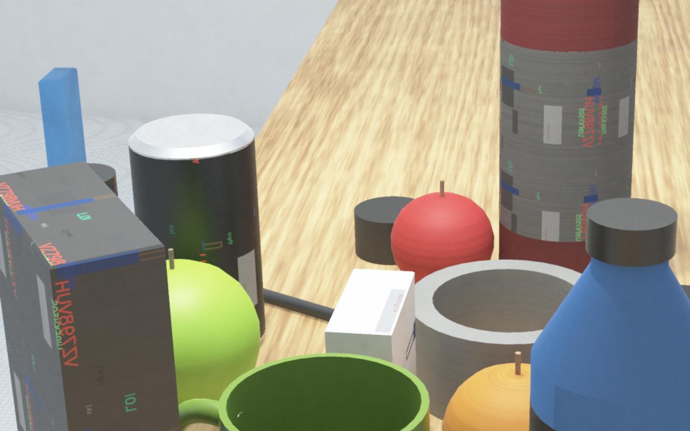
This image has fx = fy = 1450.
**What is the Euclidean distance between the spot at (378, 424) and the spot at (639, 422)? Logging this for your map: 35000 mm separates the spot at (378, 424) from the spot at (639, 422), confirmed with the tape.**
About 143 mm, going by the photo. Is 35000 mm a typo?

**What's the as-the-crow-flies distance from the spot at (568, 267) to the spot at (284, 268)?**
179 mm

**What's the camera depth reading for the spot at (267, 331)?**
815 mm

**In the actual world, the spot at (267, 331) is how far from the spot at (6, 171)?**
2490 mm

